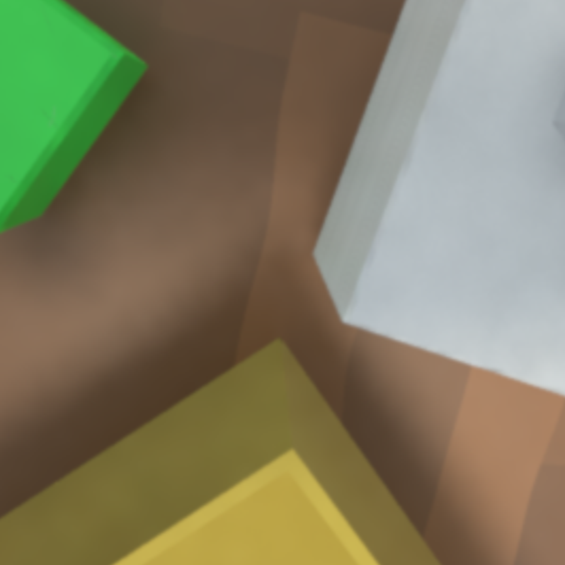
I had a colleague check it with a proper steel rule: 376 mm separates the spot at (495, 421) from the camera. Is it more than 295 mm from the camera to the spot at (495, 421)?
yep

